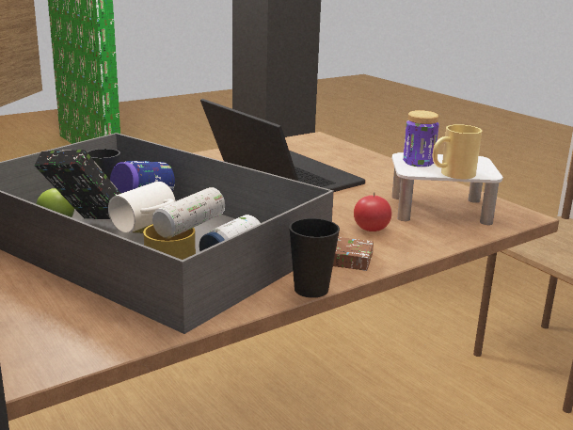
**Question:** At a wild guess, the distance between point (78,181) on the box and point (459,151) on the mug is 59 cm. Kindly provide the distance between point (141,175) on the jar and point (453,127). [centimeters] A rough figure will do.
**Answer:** 65 cm.

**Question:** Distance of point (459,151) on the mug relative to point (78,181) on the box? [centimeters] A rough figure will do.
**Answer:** 75 cm.

